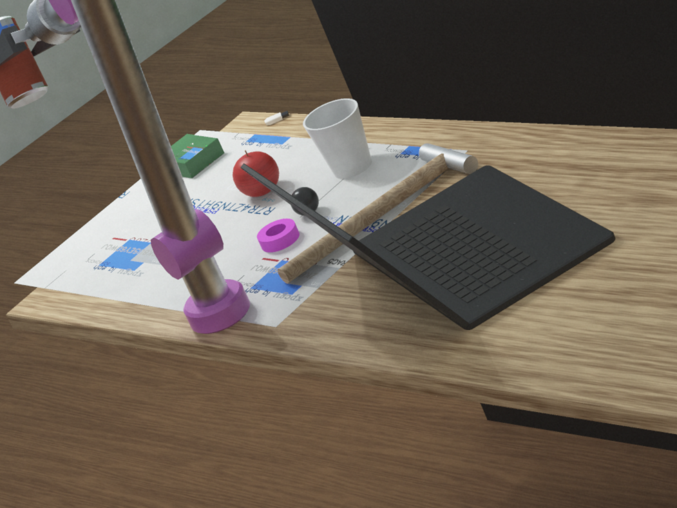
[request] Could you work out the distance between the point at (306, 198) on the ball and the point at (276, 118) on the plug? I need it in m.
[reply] Somewhere around 0.38 metres.
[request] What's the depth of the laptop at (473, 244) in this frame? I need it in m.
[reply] 2.99 metres.
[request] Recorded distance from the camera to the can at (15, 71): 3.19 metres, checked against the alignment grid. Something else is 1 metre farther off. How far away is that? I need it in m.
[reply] Going by the figure you gave, it's 4.19 metres.
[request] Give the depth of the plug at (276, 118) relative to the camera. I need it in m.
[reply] 3.6 metres from the camera.
